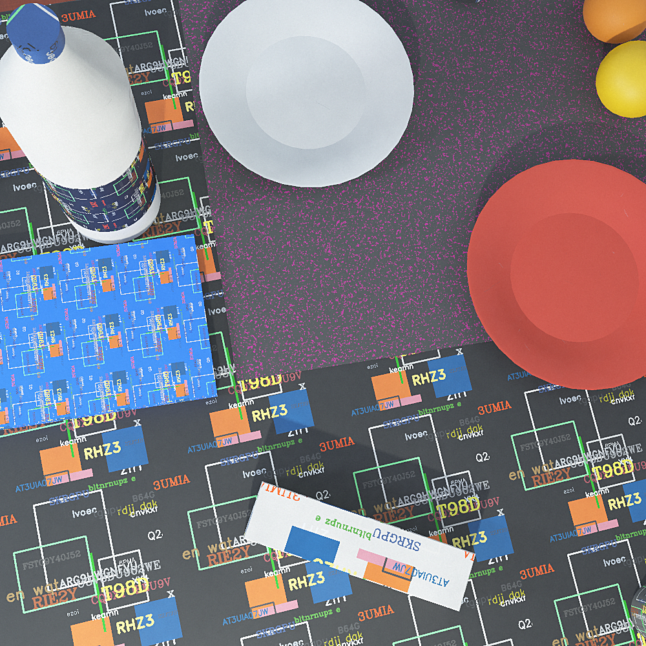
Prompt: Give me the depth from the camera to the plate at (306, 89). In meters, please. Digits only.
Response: 0.834

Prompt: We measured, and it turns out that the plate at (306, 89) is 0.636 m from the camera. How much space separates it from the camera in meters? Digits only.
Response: 0.636

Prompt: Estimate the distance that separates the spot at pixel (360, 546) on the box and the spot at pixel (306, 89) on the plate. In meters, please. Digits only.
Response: 0.326

